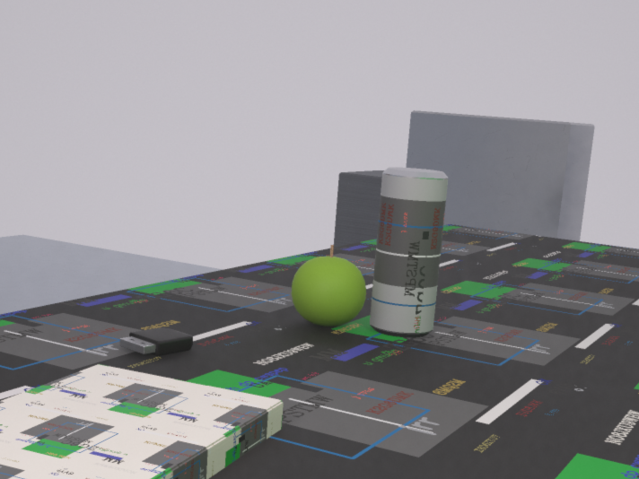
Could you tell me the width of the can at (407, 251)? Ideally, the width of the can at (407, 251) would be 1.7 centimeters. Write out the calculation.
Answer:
Distance from the camera ≈ 77.0 cm
Edges: (376, 249), (439, 255)
Apparent span = sqrt((439 - 376)^2 + (255 - 249)^2) = 63 px
Focal length ≈ 960 px
True span = distance from the camera * apparent span / focal length = 77.0 * 63 / 960 = 5.1 cm
